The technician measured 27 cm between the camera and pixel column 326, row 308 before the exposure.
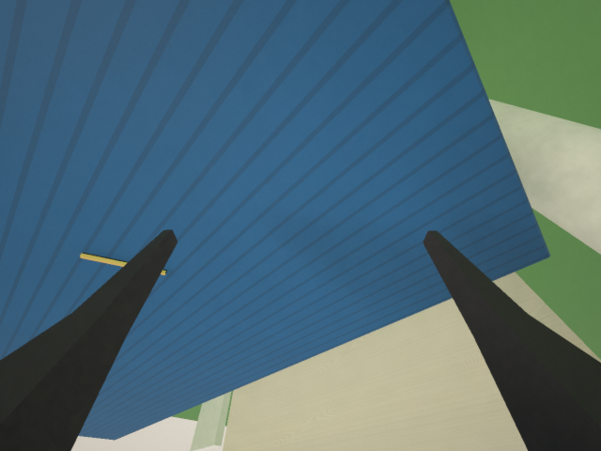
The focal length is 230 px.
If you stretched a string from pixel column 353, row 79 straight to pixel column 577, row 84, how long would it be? Approximately 181.7 cm
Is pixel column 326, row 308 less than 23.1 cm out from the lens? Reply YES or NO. NO
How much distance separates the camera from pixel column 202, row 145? Approximately 14.8 cm
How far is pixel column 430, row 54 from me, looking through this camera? Approximately 12 cm
